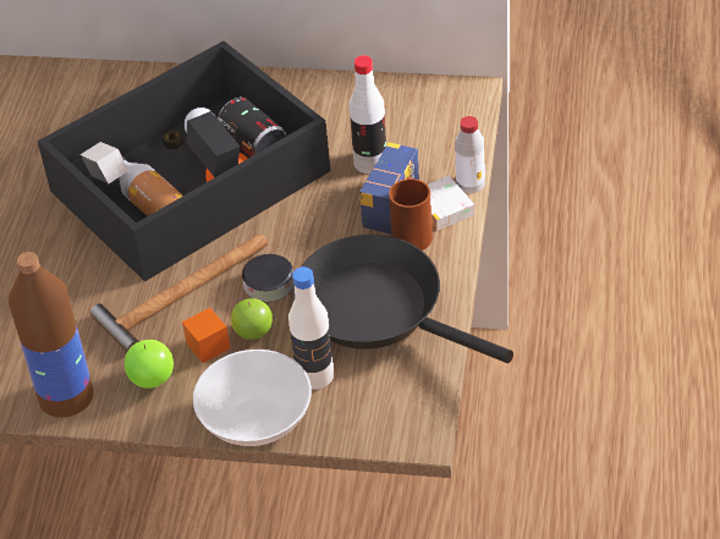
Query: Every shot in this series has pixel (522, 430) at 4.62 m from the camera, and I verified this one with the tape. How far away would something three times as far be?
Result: That would be 13.86 m.
